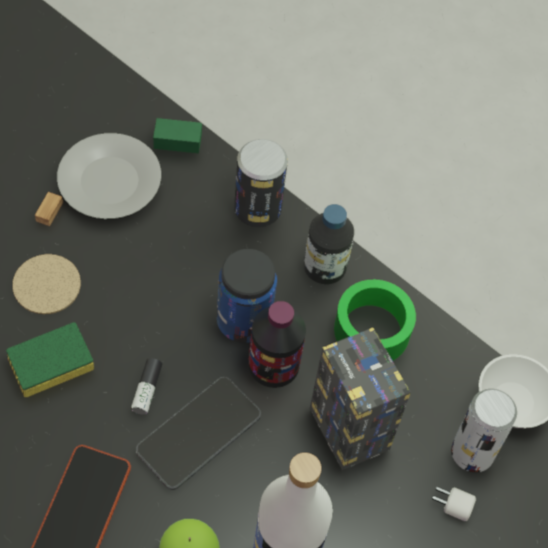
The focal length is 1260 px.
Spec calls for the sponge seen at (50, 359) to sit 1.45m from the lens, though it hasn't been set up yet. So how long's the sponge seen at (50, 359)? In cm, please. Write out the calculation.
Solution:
Depth ≈ 158.7 cm
Opposite edges: (15, 373), (85, 344)
Span in the image = √((85 − 15)² + (373 − 344)²) = 76 px
True span = depth × span in the image / focal length = 158.7 × 76 / 1260 = 9.6 cm
